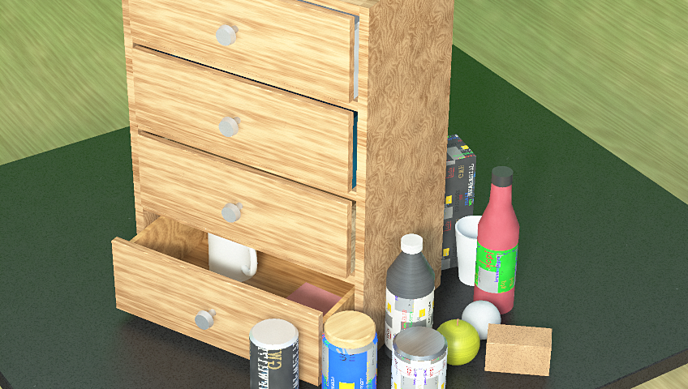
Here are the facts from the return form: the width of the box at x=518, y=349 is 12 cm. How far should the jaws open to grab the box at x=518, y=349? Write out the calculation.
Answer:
Actual span = 12.0 cm (your figure)
No estimate is needed, so the answer is 12.0 cm.
